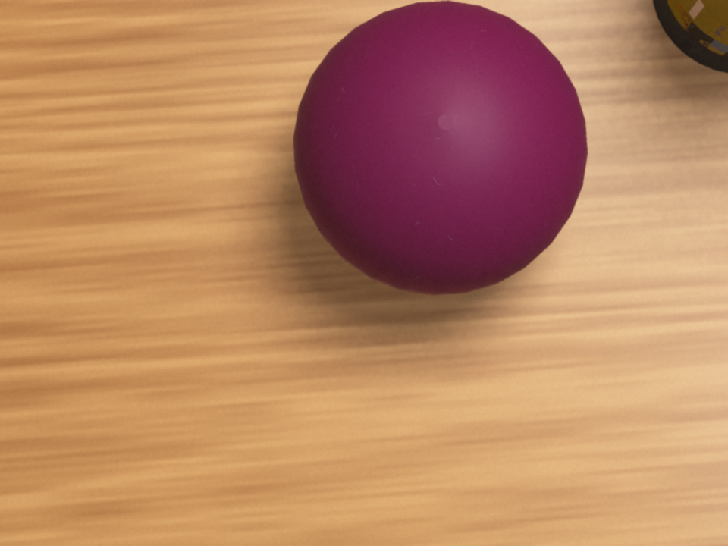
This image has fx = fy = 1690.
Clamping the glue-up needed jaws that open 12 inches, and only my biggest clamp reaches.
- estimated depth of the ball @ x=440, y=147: 13.9 inches
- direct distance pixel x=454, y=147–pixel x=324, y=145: 1.2 inches
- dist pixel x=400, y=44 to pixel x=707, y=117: 3.9 inches
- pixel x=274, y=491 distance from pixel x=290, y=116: 3.6 inches
